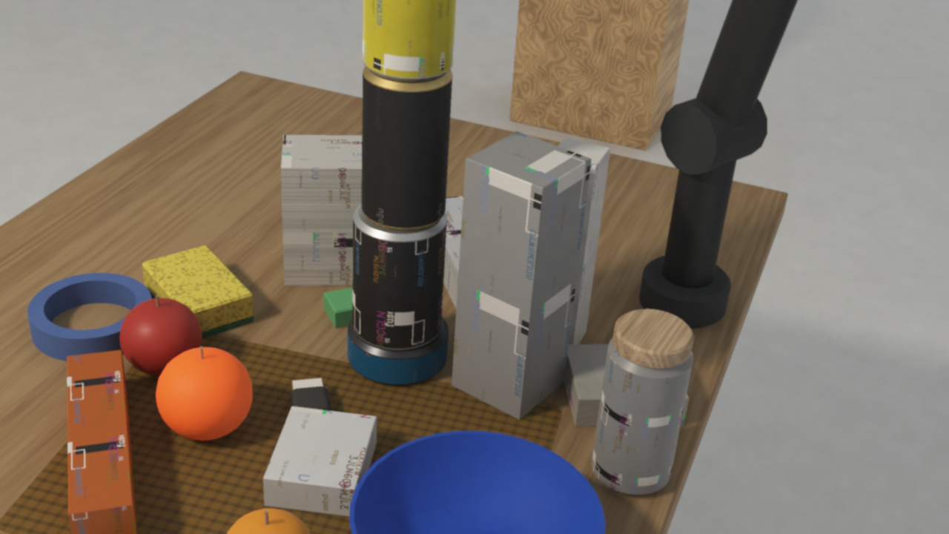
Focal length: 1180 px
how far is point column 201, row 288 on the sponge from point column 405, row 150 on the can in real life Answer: Approx. 0.268m
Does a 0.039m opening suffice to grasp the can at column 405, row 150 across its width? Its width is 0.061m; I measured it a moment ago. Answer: No
